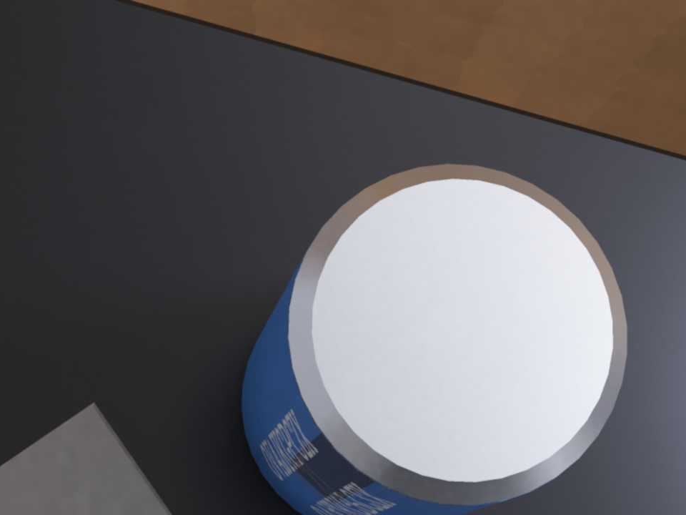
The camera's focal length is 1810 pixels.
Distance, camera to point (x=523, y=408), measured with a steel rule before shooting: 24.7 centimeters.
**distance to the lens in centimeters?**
24.7

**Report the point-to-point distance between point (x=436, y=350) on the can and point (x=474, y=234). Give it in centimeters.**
1.7

